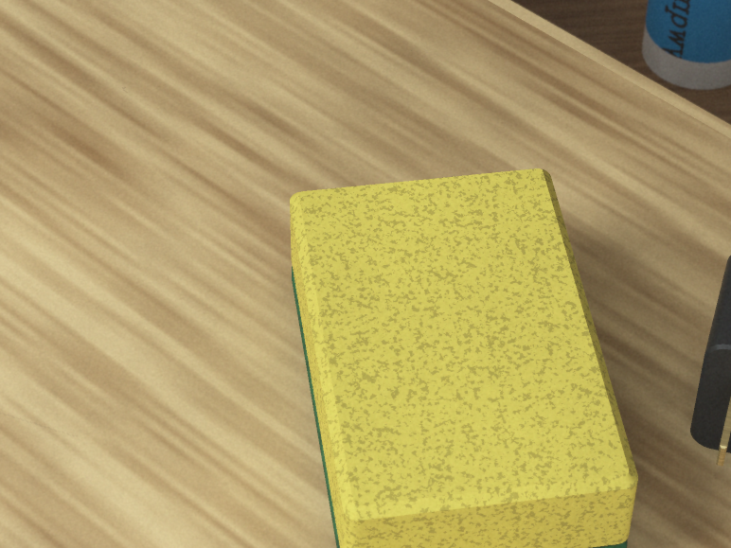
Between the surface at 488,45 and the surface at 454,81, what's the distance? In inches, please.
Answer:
0.6
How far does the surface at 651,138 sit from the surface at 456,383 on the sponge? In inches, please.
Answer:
4.6
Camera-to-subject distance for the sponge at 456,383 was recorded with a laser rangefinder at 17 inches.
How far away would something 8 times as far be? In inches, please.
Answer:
136
